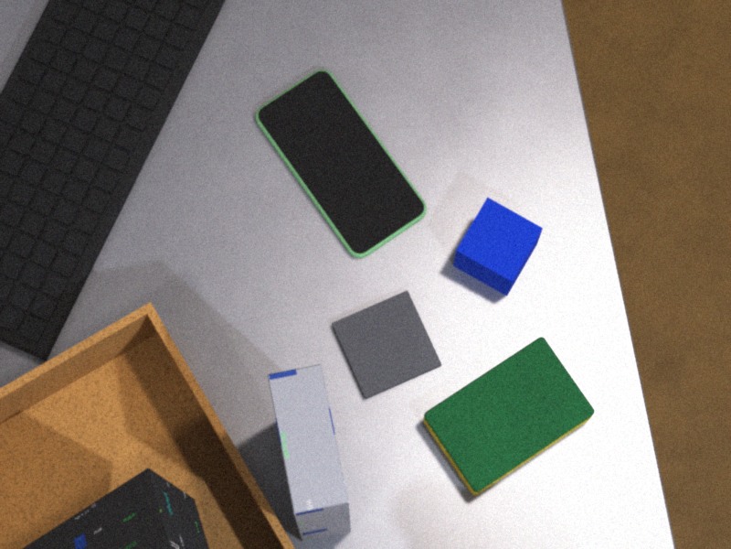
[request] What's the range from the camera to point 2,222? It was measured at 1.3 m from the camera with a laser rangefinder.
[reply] 1.3 m
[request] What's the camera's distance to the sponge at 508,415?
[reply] about 1.26 m
